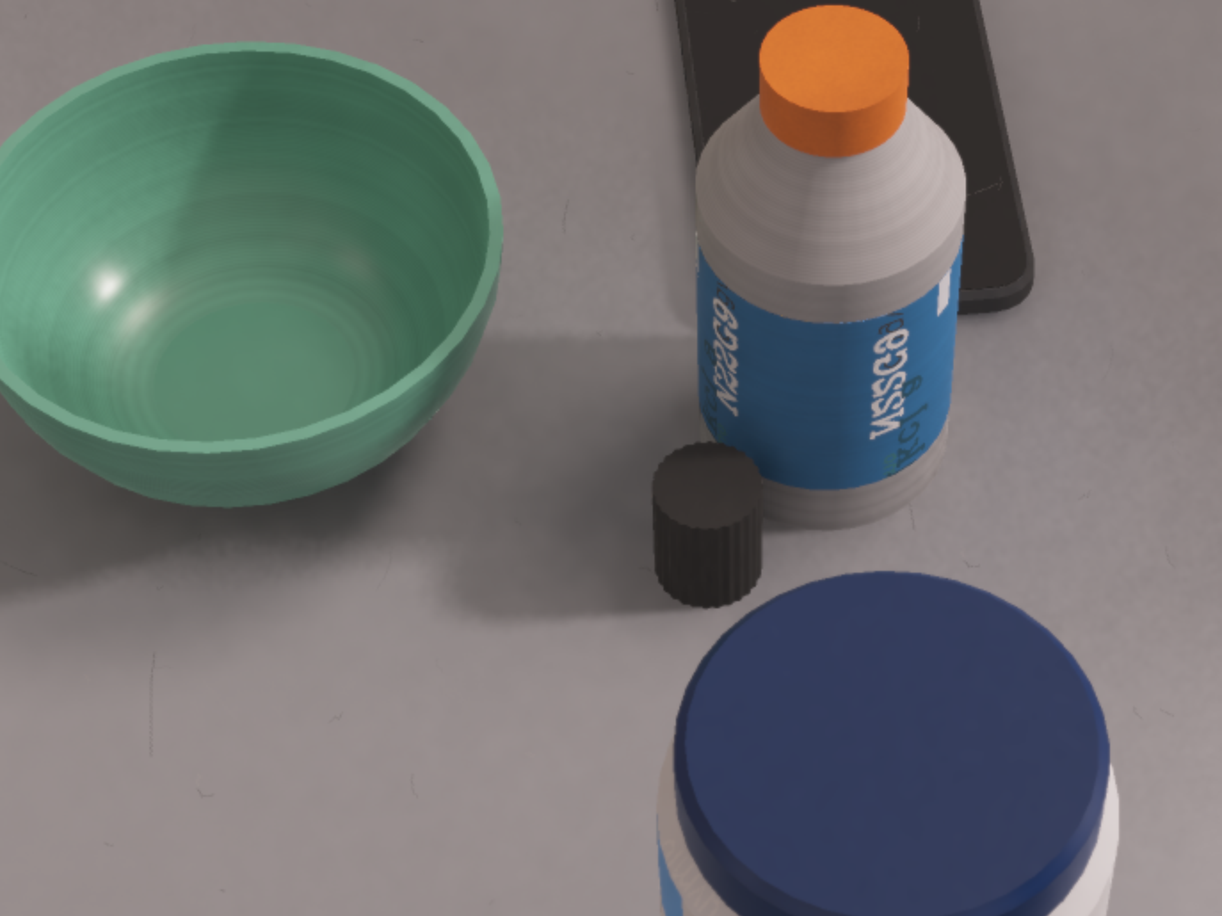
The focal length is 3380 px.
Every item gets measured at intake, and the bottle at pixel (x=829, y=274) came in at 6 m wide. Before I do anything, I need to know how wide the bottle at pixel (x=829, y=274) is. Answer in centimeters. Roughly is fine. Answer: I think there's been a mix-up: it looks like 6 centimeters, not 6 m.
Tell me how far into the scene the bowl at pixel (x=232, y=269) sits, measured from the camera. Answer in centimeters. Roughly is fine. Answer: Roughly 80 centimeters from the viewpoint.
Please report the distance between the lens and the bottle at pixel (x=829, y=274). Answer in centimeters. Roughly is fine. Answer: Maybe 69 centimeters.
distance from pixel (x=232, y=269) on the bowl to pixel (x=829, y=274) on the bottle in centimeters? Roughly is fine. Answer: It's about 17 centimeters.
